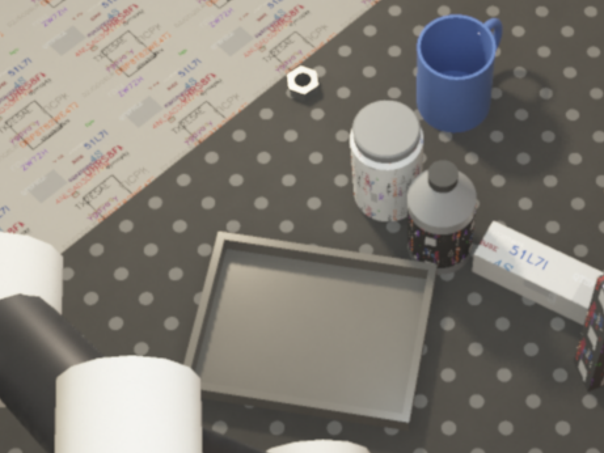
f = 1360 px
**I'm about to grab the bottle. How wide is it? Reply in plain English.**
Edge to edge, the bottle spans 0.07 m.

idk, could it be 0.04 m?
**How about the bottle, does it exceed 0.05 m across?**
Yes

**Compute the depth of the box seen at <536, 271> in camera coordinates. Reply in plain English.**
The box seen at <536, 271> has a depth from the camera of 1.4 m.

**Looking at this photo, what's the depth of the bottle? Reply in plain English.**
In camera coordinates, the bottle has a depth of 1.35 m.

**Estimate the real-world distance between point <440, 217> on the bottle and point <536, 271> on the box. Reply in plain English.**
As the crow flies, point <440, 217> on the bottle to point <536, 271> on the box is 0.13 m.

